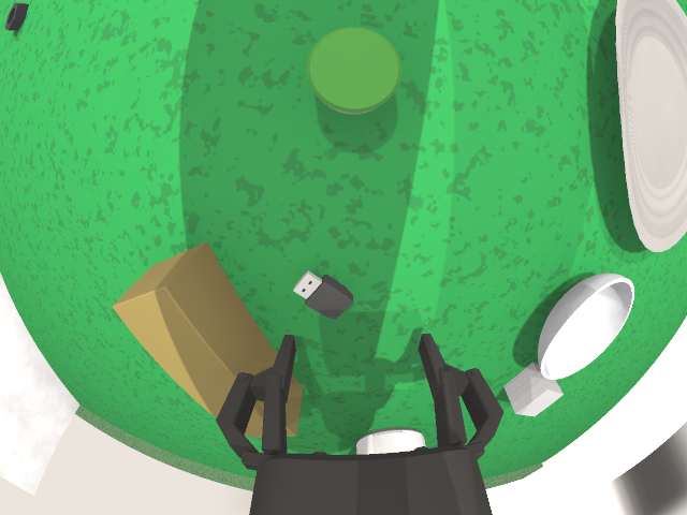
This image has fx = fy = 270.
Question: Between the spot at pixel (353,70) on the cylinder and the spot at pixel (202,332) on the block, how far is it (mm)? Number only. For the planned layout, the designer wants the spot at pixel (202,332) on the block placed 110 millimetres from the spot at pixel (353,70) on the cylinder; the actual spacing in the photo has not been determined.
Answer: 126

